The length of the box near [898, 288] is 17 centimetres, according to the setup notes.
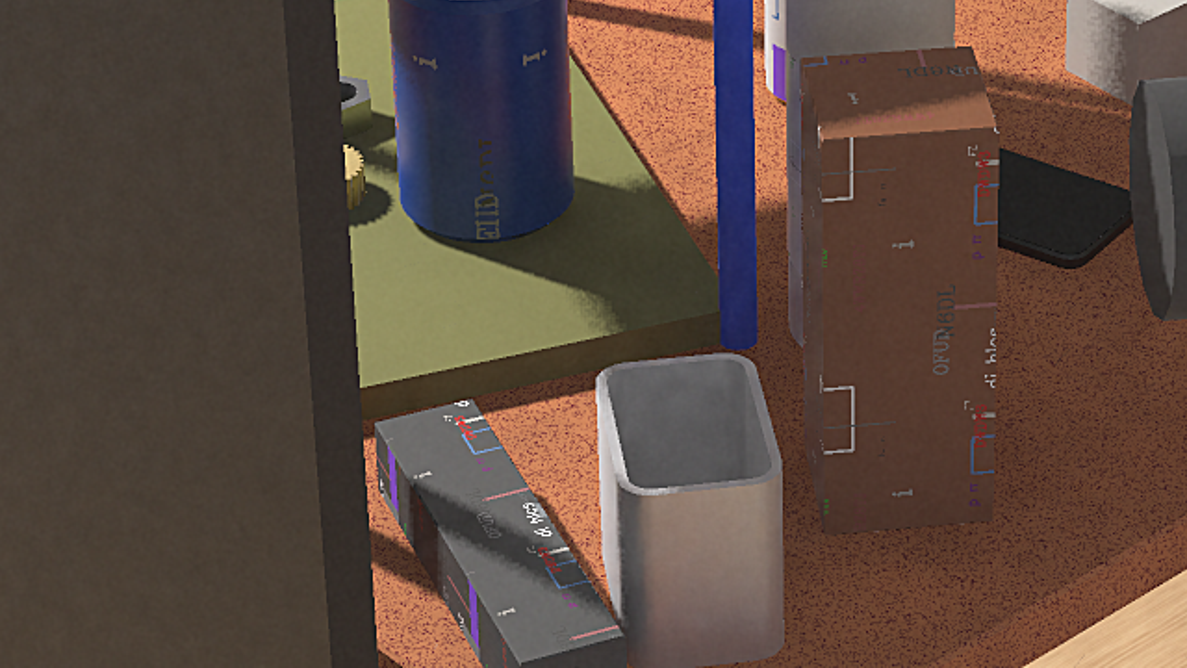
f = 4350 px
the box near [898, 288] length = 17 centimetres.
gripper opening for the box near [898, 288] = 7 centimetres.
